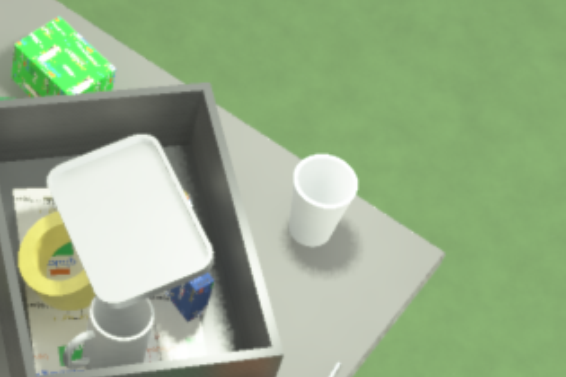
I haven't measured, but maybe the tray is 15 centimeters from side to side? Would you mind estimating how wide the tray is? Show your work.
Depth ~ 242.9 cm
Endpoints: (73, 245), (185, 196)
Apparent span = sqrt((185 - 73)**2 + (245 - 196)**2) = 122 px
Focal length ~ 2030 px
Actual span = depth * apparent span / focal length = 242.9 * 122 / 2030 = 14.6 cm
